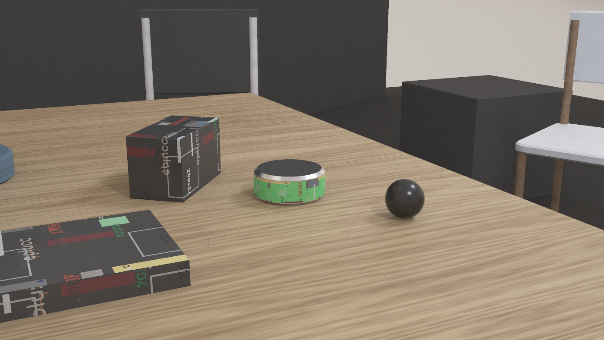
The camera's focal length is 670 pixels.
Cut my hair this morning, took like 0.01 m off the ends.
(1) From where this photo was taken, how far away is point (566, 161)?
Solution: ~3.645 m
